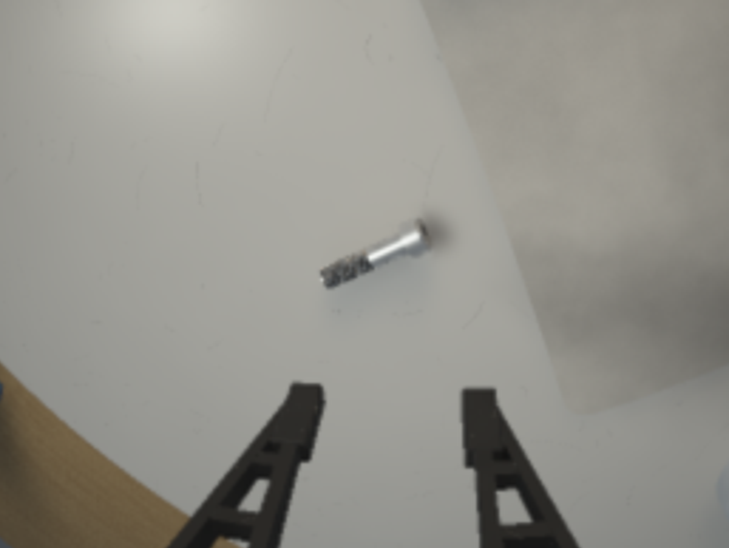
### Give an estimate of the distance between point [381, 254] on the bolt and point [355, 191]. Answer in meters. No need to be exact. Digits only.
0.03

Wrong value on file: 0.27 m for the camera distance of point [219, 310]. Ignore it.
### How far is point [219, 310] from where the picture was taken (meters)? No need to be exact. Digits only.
0.25

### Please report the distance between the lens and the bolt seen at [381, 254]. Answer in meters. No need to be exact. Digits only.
0.2

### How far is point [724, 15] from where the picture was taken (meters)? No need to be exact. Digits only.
0.14

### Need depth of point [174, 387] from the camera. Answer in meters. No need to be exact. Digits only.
0.28

